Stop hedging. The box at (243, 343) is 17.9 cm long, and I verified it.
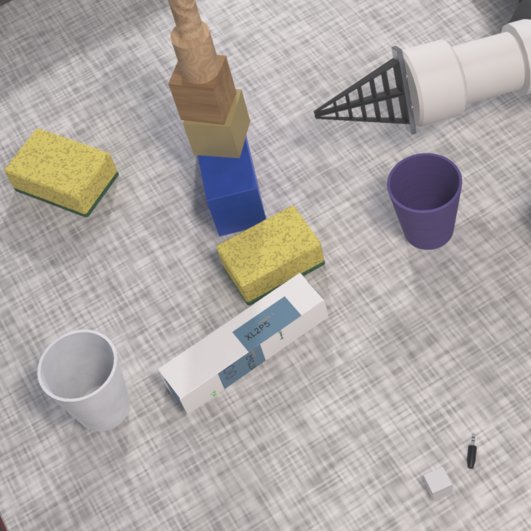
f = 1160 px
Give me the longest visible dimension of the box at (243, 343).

17.9 cm

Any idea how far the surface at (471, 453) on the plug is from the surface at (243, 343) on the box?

25 cm

